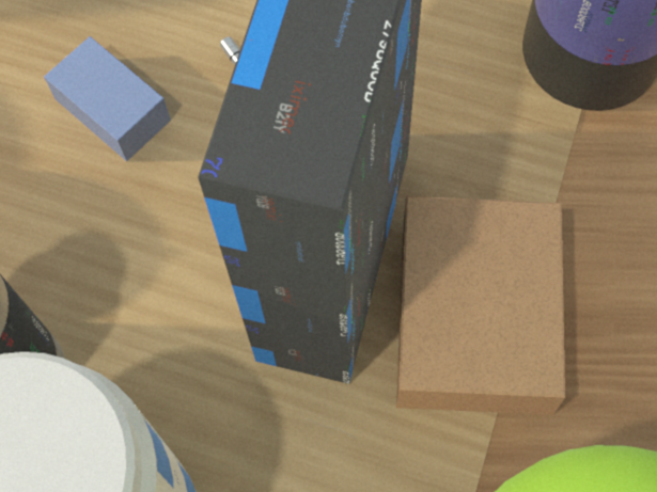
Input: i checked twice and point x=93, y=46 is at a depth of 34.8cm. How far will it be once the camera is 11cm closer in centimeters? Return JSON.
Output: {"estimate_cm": 23.8}
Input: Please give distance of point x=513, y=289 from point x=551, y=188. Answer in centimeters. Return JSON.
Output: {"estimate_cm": 4.7}
